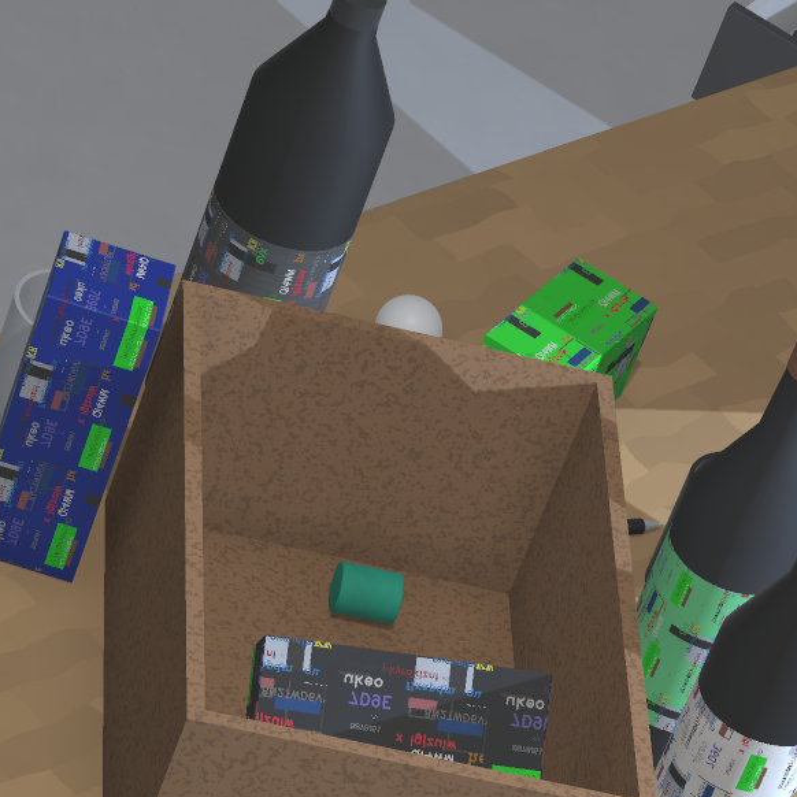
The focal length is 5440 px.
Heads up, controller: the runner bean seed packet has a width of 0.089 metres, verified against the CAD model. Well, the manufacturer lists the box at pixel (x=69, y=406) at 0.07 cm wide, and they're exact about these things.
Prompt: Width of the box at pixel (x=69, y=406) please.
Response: Roughly 0.07 metres. The 0.07 cm figure must have the wrong number or unit.

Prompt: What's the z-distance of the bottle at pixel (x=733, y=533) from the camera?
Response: 3.07 metres, roughly.

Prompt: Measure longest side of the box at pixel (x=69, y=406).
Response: 0.2 metres.

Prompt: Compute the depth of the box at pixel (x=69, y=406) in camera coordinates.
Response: I'd say 3.08 metres.

